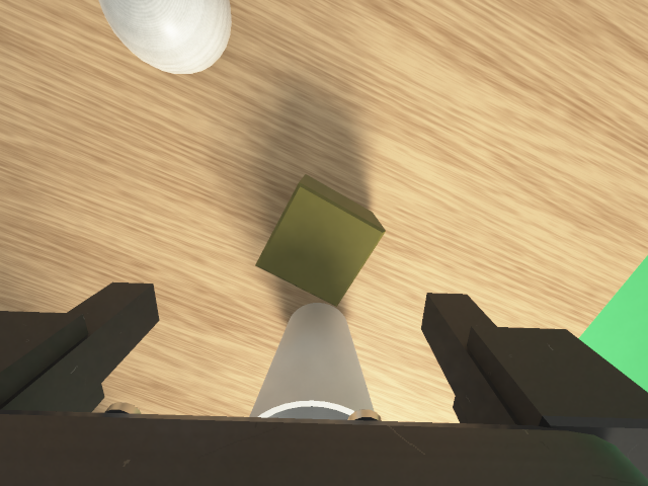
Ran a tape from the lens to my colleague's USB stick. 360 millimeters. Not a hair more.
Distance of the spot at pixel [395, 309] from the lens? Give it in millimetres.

223 millimeters

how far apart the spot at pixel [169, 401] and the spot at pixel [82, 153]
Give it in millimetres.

203 millimeters

